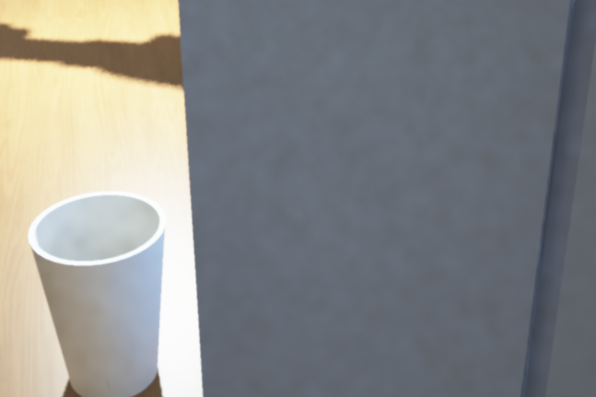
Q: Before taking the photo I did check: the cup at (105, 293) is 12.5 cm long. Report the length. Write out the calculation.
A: Physical size = 12.5 cm (your figure)
No estimate is needed, so the answer is 12.5 cm.
